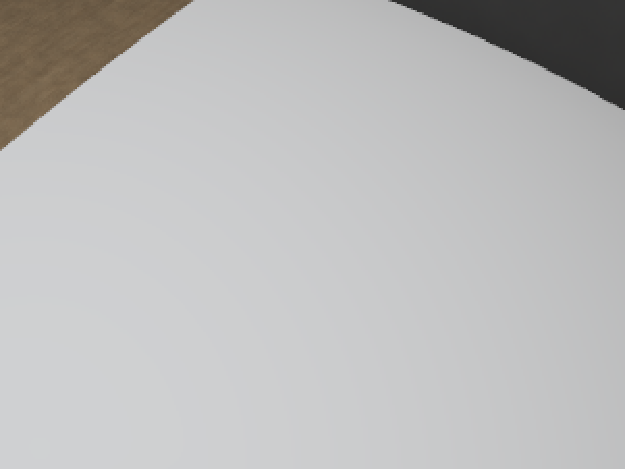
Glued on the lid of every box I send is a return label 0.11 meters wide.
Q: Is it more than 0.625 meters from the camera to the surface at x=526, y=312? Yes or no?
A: no
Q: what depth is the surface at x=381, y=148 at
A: around 0.562 meters
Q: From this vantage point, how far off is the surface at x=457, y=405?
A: around 0.403 meters
